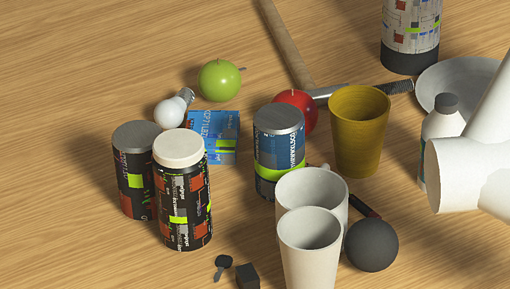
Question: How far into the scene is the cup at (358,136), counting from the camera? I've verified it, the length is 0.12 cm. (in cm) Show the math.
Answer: 0.12 cm can't be right, so I'll go by the picture.
Real span ≈ 12.5 cm
Edge pixels: (359, 85), (359, 178)
Span in pixels = 178 - 85 = 93 px
Focal length ≈ 1120 px
Distance from the camera = focal length × real span / span in pixels = 1120 × 12.5 / 93 = 150.5 cm
